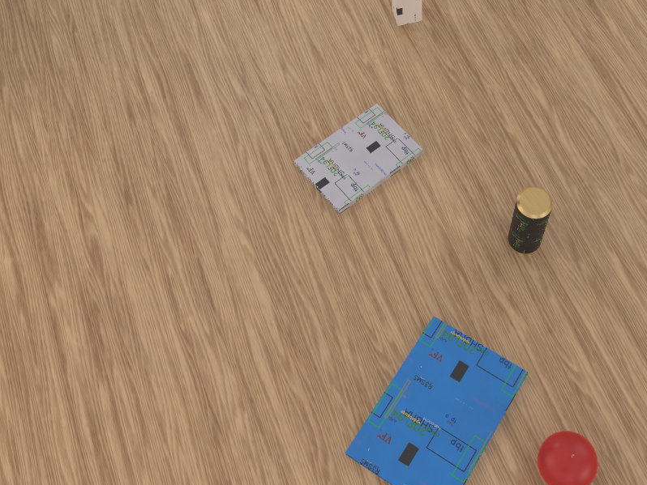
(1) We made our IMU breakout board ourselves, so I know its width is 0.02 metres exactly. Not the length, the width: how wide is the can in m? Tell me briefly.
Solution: Just about 0.05 metres.
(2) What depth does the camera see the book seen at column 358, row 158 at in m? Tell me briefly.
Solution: Maybe 1.4 metres.
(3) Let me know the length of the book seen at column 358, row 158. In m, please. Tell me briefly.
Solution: Approximately 0.18 metres.
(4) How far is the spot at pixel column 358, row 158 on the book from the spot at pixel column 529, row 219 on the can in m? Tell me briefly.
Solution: Around 0.33 metres, point to point.
